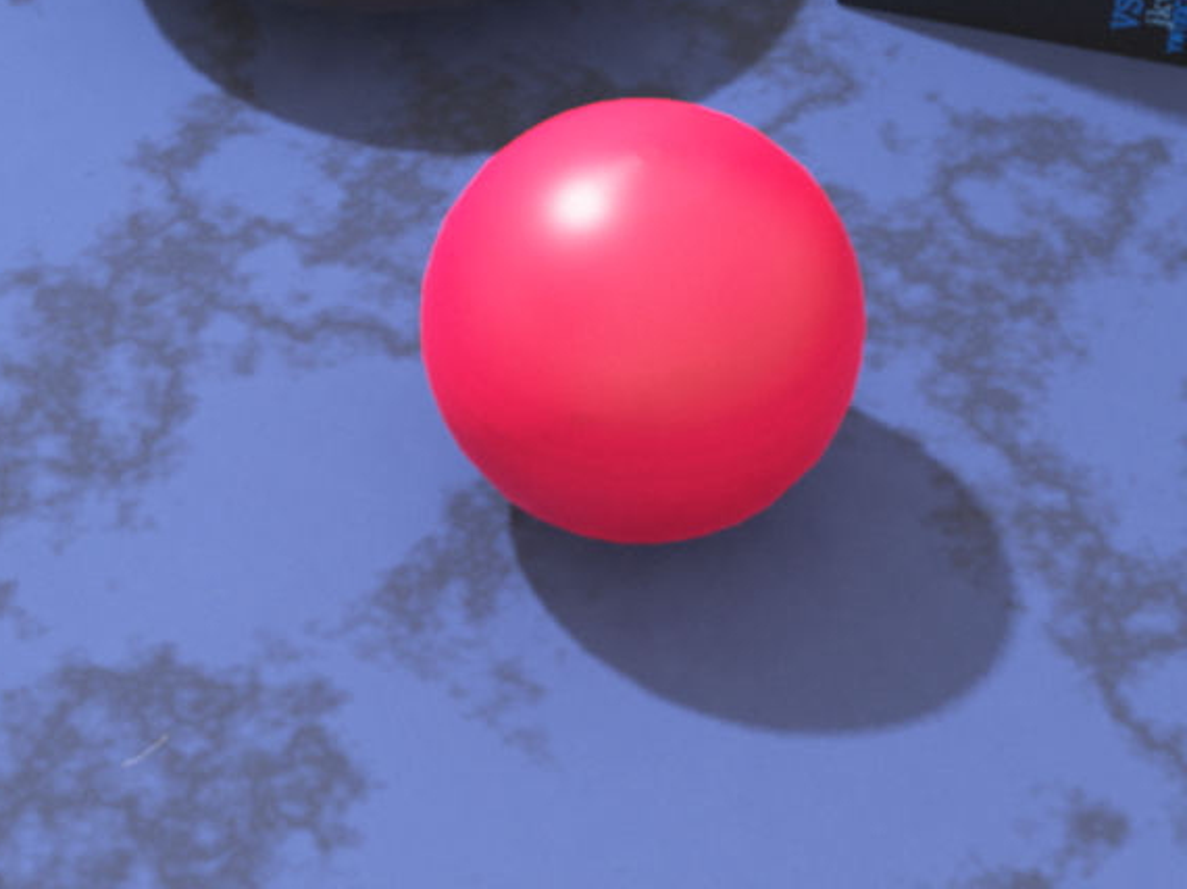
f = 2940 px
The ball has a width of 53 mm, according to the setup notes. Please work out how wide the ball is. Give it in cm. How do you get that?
Actual size: about 5.3 cm (given)
No estimate is needed, so the answer is 5.3 cm.
